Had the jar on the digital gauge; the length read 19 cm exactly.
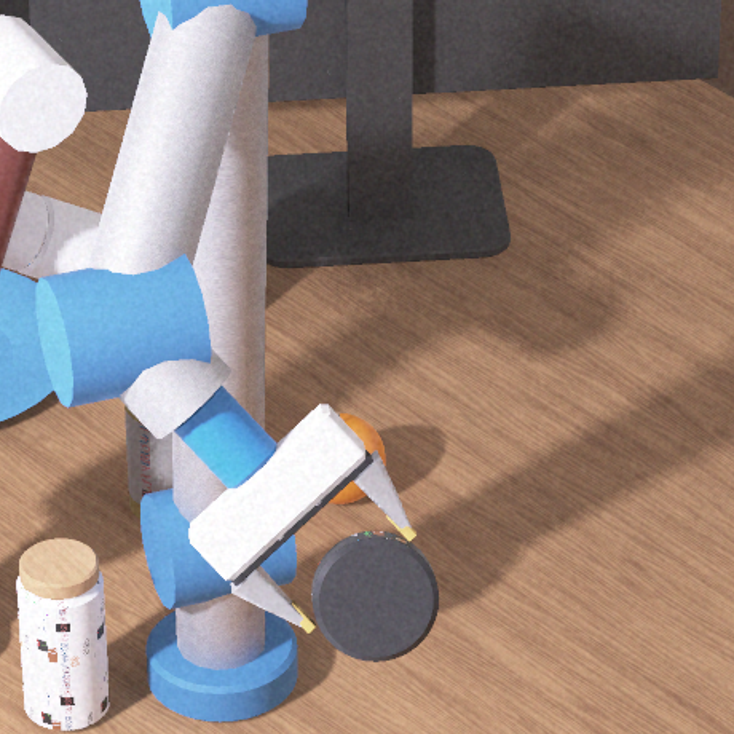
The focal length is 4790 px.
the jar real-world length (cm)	19
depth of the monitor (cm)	520
